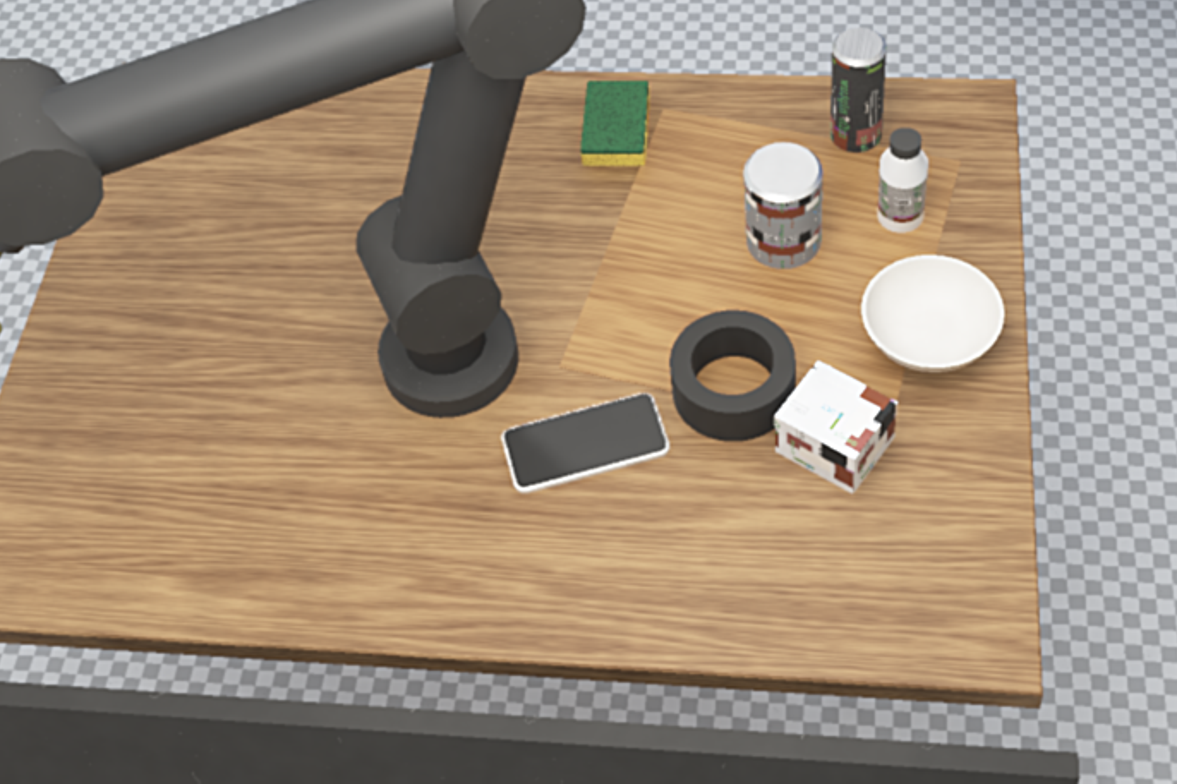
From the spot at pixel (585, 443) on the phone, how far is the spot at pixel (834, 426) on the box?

0.23 m

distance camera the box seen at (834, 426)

1.59 m

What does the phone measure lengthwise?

0.14 m

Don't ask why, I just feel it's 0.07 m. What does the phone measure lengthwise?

0.14 m

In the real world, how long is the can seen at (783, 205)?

0.12 m

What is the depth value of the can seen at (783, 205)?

1.7 m

